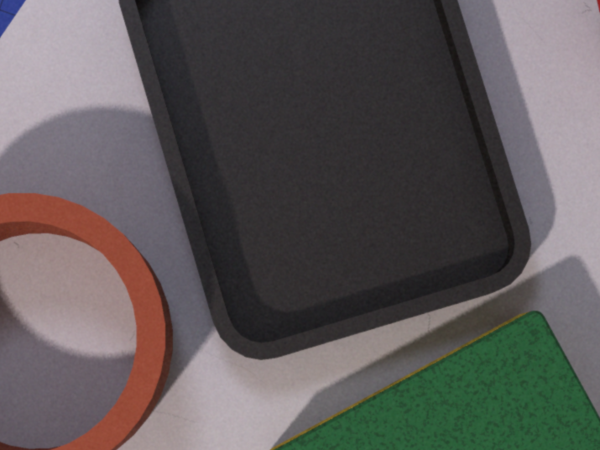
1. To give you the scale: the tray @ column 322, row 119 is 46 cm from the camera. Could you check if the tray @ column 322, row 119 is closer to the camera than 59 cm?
yes
